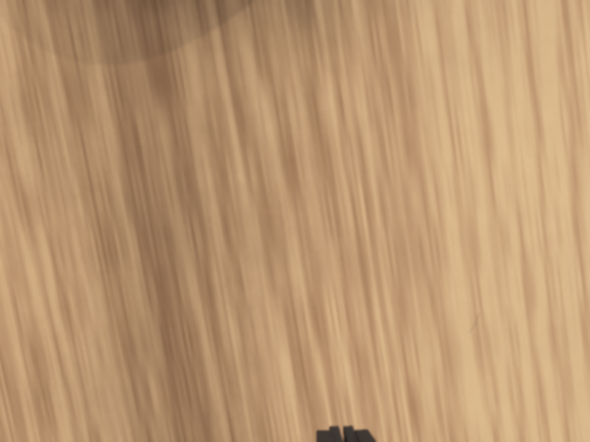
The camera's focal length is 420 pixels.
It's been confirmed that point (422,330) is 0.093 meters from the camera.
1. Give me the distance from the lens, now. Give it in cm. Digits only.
9.3
